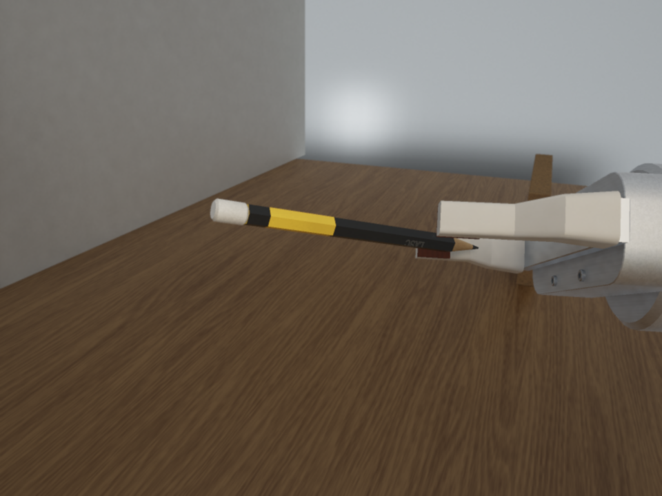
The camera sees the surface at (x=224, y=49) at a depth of 3.77 metres.
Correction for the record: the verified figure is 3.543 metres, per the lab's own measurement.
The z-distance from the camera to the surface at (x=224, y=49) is 3.543 metres.
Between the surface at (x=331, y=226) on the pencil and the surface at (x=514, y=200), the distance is 3.62 metres.
